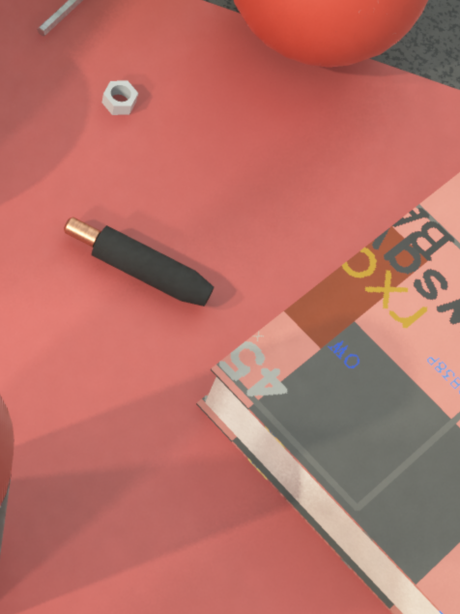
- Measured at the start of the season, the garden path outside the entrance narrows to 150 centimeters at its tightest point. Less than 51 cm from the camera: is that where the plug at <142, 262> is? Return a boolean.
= True
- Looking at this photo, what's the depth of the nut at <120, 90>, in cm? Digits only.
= 44.2
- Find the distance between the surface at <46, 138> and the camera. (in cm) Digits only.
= 43.1
